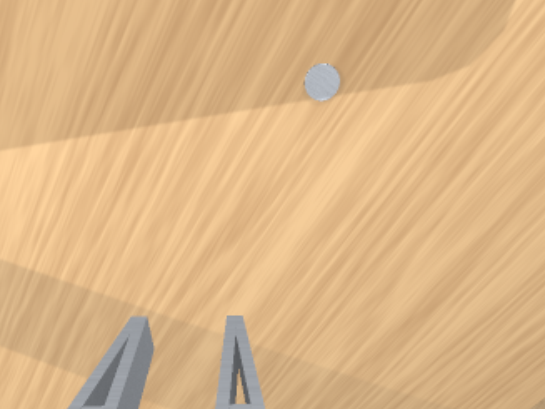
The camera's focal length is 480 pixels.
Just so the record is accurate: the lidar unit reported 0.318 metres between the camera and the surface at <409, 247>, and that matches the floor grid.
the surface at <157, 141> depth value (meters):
0.279
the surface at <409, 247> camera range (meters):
0.318
